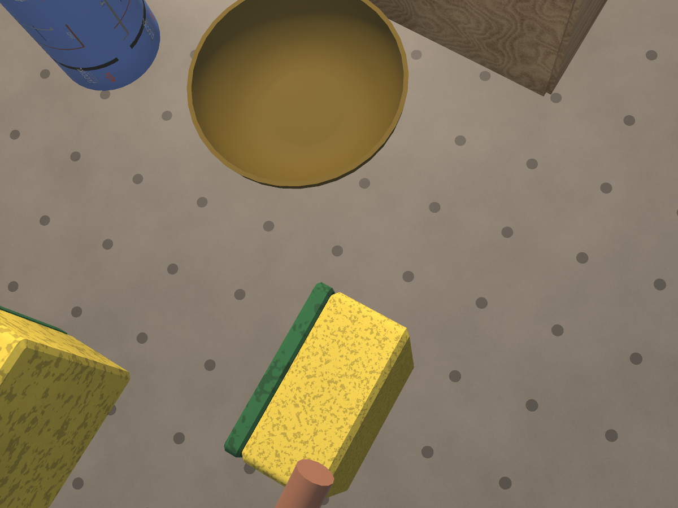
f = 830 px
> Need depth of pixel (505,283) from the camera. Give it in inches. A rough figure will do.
Approx. 21 in
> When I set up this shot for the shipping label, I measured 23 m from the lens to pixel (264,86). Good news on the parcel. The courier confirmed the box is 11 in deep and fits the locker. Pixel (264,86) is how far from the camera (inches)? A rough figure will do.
I think there's been a mix-up: it looks like 23 in, not 23 m.
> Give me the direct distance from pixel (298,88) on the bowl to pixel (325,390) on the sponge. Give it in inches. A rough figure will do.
Approx. 14 in
